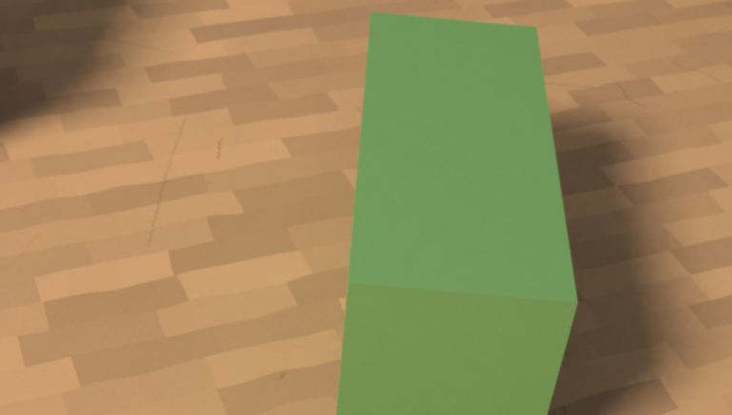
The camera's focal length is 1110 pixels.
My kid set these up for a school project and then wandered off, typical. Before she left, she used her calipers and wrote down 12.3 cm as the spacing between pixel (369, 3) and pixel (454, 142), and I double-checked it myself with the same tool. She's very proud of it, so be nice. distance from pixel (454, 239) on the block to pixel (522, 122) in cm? 3.3
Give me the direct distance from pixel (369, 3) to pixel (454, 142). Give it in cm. 12.3
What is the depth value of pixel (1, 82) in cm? 25
